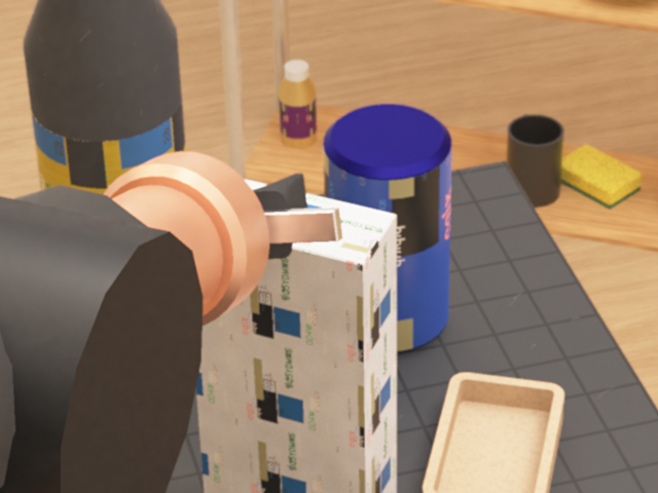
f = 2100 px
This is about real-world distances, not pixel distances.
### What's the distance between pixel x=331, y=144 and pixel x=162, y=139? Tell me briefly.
About 88mm, straight-line.

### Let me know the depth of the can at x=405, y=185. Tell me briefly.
Looks like 1054mm.

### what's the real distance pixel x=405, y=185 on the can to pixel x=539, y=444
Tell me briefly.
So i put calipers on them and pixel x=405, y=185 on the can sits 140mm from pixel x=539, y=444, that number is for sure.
140mm, as you mentioned.

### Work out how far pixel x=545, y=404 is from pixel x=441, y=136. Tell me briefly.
140mm

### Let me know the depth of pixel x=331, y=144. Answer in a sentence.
The camera is 1015mm from pixel x=331, y=144.

